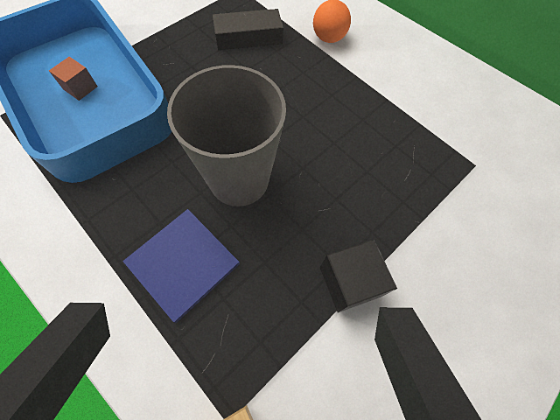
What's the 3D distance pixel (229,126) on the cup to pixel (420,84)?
26cm
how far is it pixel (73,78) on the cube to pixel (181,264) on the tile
25cm
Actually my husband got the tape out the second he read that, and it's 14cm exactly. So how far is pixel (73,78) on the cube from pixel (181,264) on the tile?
14cm
